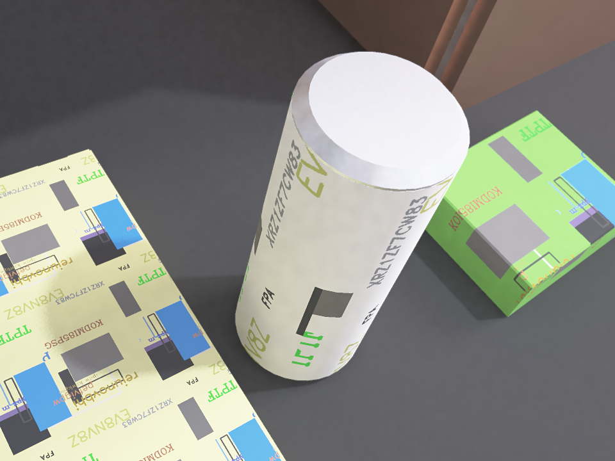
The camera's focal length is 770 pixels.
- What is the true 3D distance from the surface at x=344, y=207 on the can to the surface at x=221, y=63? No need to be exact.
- 0.22 m
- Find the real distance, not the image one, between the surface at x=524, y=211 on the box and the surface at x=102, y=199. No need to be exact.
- 0.19 m
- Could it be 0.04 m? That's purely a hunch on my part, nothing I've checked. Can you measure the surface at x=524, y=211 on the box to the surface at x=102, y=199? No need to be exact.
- 0.19 m
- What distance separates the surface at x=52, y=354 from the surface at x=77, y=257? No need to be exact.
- 0.04 m
